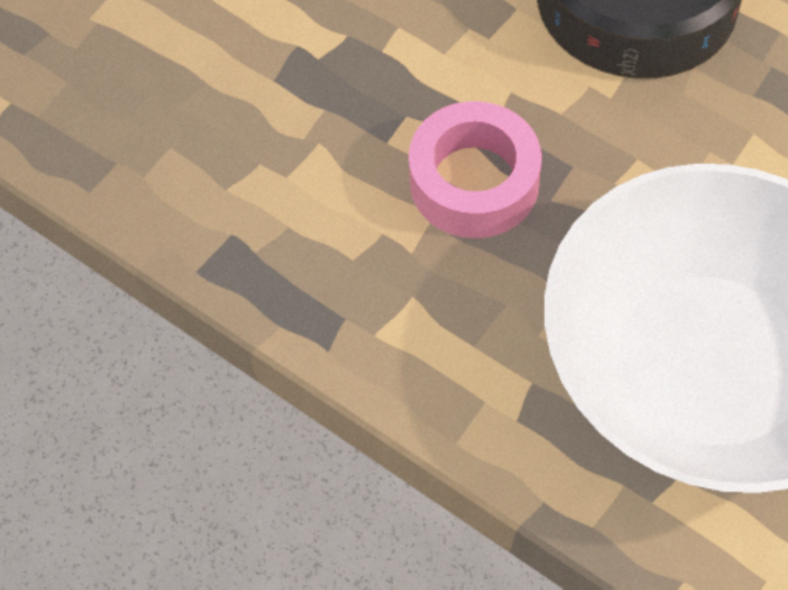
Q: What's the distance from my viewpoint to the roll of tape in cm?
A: Roughly 59.4 centimeters.
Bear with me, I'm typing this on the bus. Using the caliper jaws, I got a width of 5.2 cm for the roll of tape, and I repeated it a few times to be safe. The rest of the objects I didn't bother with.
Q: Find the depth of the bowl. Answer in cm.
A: Roughly 57.9 centimeters.
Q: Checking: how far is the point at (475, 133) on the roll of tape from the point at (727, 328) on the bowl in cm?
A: Roughly 12.9 centimeters.
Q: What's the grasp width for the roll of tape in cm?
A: 5.2 centimeters.
